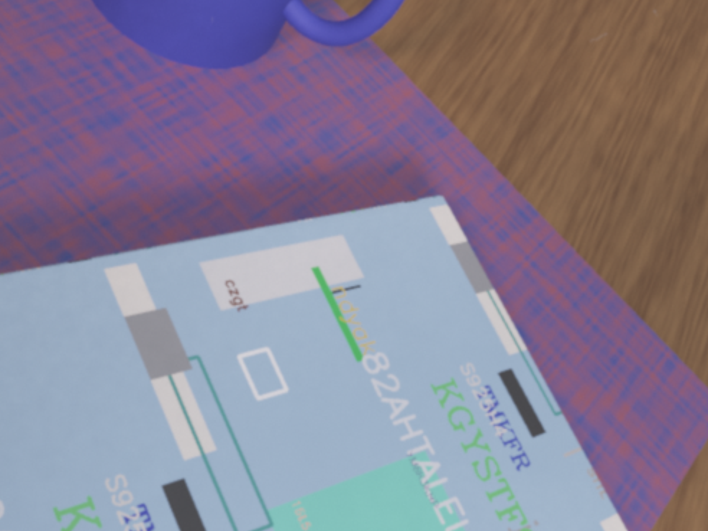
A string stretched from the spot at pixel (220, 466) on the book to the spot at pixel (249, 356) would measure 4 cm.
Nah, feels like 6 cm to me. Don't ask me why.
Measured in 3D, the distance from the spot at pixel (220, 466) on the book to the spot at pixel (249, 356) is 4 cm.
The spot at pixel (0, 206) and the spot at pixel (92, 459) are 10 cm apart.
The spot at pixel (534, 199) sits 45 cm from the camera.
